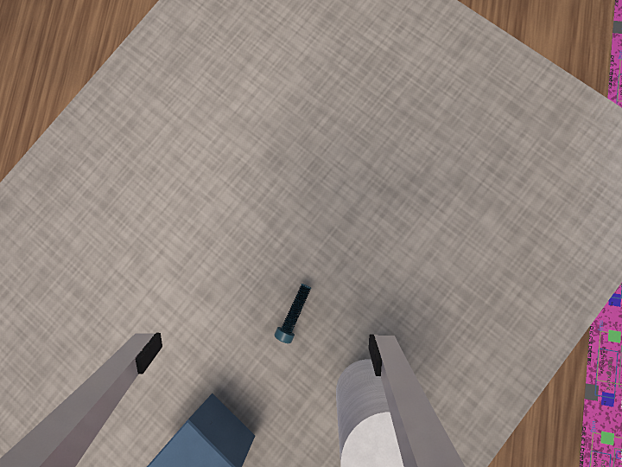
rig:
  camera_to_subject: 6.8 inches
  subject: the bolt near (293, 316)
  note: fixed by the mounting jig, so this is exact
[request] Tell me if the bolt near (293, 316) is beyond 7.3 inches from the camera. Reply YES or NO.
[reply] NO
